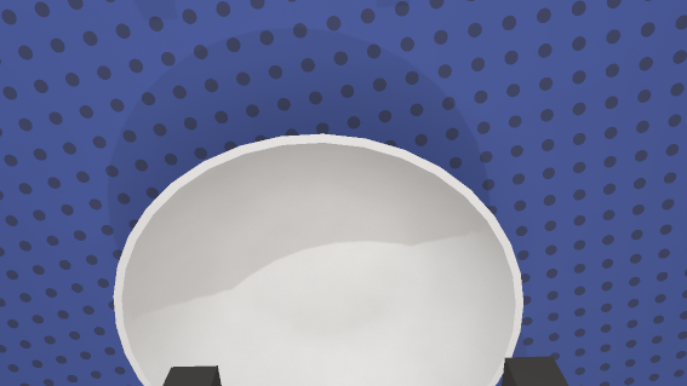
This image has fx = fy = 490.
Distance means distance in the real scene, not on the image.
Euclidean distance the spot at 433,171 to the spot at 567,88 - 0.074 metres.
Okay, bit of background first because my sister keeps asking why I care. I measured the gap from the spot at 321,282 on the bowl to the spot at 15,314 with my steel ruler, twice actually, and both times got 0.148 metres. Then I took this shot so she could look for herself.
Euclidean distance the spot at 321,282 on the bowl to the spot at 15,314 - 0.148 metres.
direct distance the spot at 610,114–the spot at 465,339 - 0.112 metres.
